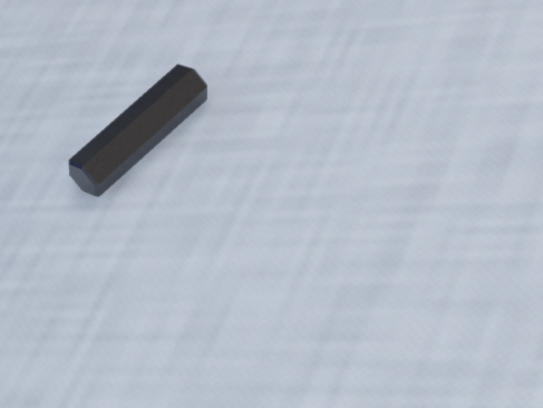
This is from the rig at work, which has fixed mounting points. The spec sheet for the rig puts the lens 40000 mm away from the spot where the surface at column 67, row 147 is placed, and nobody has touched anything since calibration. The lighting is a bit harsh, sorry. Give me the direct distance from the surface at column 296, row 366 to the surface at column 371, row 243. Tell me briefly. ~29 mm
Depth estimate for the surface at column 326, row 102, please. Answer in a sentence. It's 360 mm away.
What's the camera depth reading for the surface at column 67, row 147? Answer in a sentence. That 40000 mm doesn't fit this picture. I'd estimate 379 mm.
